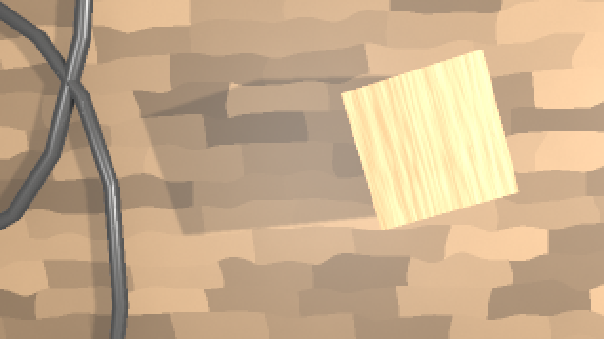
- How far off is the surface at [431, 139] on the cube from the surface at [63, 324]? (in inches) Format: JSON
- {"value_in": 6.6}
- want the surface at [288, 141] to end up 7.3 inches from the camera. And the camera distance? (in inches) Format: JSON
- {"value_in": 7.5}
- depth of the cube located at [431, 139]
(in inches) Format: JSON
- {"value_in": 5.5}
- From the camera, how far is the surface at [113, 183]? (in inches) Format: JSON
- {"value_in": 7.9}
